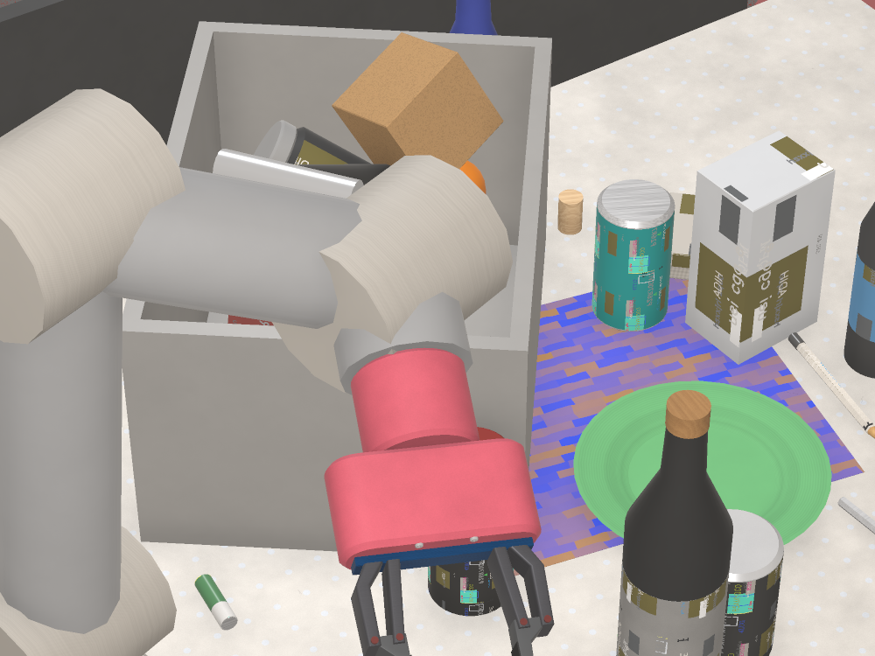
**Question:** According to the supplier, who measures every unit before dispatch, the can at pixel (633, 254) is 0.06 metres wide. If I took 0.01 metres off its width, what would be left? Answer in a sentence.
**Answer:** Going by the figure you gave, it's 0.05 metres.

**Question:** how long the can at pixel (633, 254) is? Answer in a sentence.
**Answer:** The span of the can at pixel (633, 254) along its longest direction is 0.12 metres.

